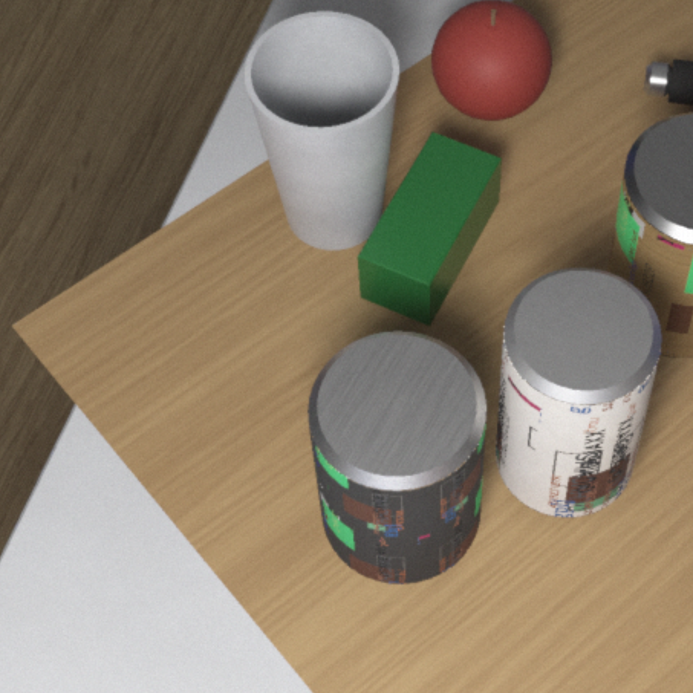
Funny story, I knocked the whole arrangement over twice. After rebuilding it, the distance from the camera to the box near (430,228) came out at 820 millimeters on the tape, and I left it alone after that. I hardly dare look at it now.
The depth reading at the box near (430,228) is 820 millimeters.
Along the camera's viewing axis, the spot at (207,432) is 816 millimeters out.
